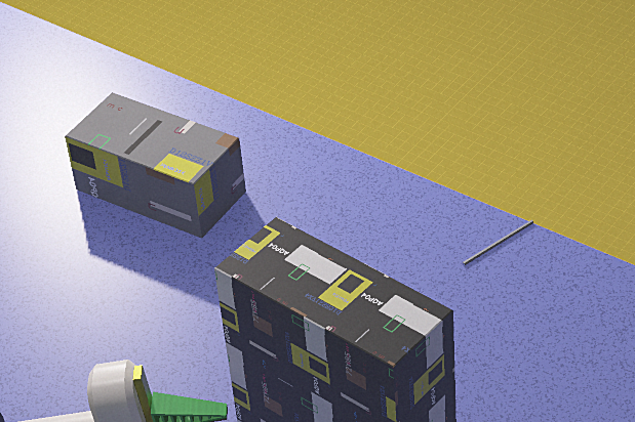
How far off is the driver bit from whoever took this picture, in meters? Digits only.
1.6
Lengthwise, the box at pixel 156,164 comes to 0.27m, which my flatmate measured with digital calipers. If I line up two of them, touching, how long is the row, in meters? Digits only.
0.54
